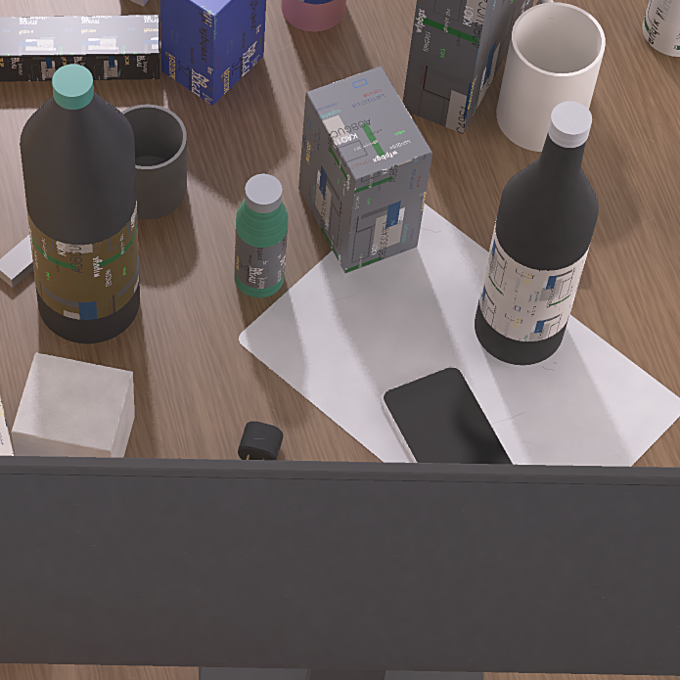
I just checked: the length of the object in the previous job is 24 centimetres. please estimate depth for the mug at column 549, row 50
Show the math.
True size ≈ 13.2 cm
Endpoints: (529, 148), (567, 4)
Size in the image = √((567 - 529)² + (148 - 4)²) = 149 px
Focal length ≈ 2220 px
Depth = focal length · true size / size in the image = 2220 · 13.2 / 149 = 196.7 cm
